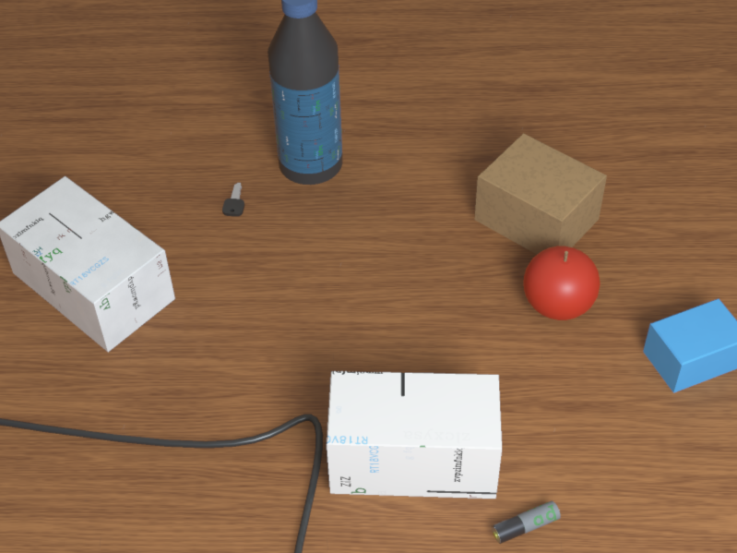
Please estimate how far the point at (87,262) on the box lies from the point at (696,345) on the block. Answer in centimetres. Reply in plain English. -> The 3D distance between the point at (87,262) on the box and the point at (696,345) on the block comes to 49.4cm.
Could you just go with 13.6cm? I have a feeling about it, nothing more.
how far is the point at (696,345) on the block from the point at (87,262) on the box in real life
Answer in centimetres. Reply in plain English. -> The point at (87,262) on the box and the point at (696,345) on the block are 49.4cm apart.
